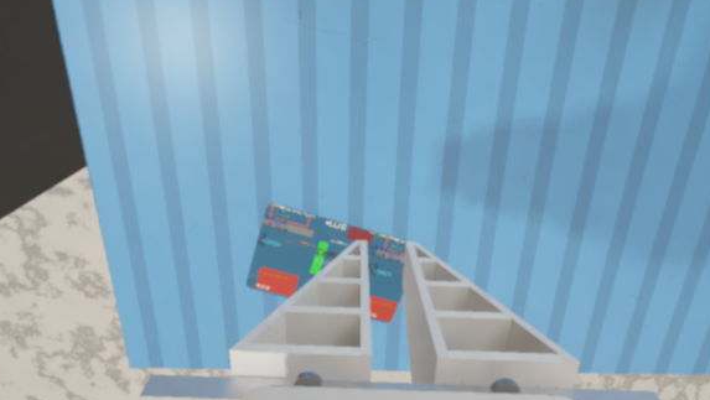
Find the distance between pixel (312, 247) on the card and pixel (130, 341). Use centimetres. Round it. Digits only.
13
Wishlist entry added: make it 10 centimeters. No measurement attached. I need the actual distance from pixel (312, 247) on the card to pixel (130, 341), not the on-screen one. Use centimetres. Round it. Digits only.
13
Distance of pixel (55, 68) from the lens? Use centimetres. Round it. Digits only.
58
